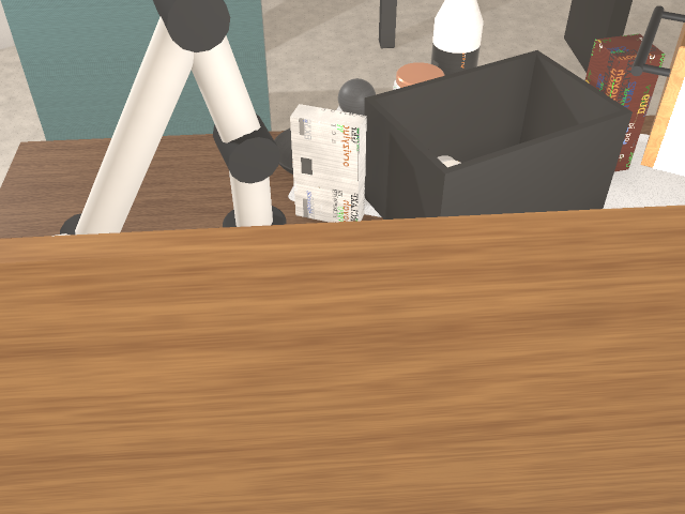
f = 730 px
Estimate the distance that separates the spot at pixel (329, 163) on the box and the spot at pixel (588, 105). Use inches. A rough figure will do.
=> Looks like 15in.
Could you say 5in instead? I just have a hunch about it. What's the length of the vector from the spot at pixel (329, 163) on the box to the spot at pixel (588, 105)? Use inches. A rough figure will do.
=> Close to 15in.
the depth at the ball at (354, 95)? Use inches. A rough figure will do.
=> Maybe 49in.
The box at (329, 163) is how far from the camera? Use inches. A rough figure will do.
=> Somewhere near 40in.
